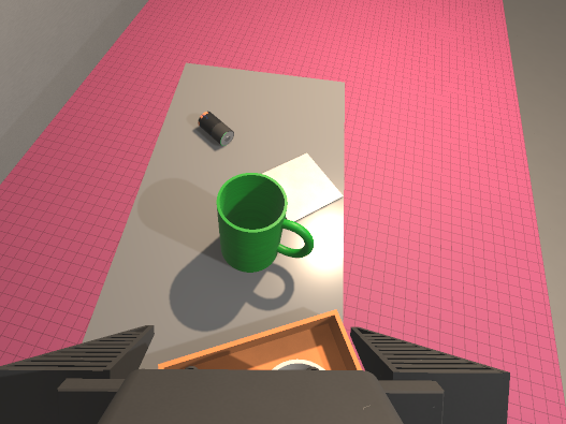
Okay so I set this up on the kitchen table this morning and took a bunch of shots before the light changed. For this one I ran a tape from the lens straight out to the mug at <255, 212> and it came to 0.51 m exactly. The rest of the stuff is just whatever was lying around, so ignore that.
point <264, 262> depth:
0.48 m
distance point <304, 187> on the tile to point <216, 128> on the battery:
0.167 m
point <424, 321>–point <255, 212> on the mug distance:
0.256 m
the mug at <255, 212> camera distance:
0.51 m
